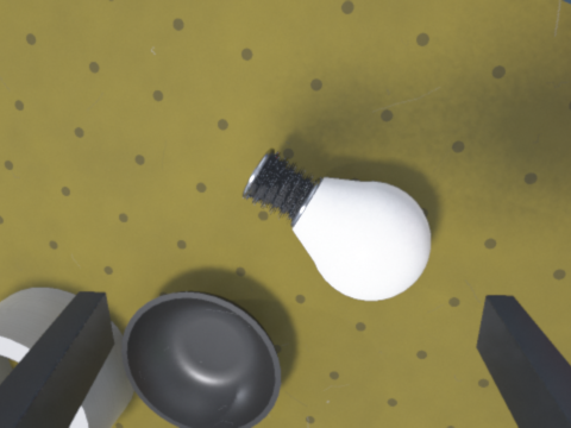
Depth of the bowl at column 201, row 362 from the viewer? approximately 273 mm
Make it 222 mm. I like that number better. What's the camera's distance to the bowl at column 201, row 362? approximately 273 mm
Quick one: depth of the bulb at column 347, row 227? approximately 187 mm
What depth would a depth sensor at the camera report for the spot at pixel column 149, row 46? approximately 227 mm
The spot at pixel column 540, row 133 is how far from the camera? approximately 204 mm
